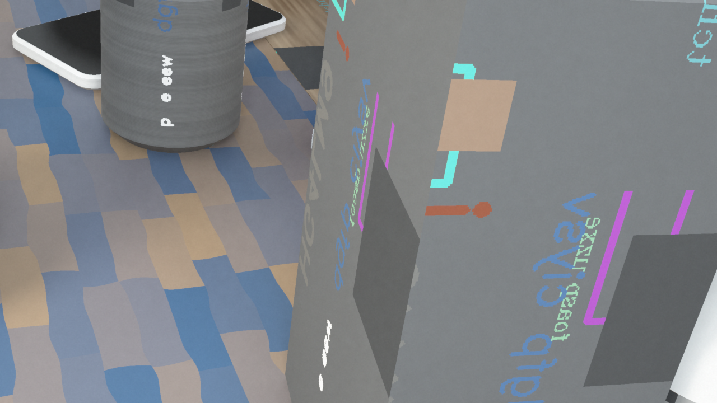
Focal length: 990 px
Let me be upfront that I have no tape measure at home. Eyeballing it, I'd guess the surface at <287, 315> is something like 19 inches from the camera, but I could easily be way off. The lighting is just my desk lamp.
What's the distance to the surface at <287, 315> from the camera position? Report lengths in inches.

Around 14.3 inches.

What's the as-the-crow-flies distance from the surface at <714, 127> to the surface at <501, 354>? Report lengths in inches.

Close to 2.5 inches.

